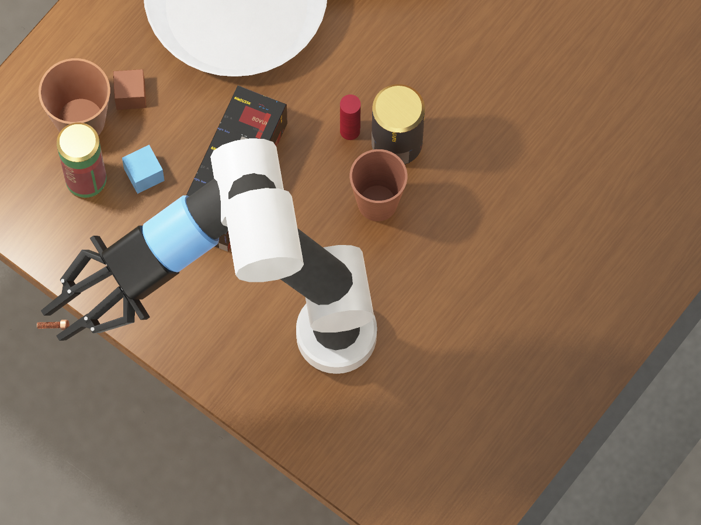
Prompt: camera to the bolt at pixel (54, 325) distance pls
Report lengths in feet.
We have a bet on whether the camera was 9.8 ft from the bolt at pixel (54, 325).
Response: 11.4 ft

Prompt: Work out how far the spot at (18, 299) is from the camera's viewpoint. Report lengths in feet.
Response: 14.4 ft

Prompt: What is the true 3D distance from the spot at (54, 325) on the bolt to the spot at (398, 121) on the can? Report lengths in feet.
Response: 1.7 ft

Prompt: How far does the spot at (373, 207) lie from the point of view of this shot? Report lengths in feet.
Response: 12.1 ft

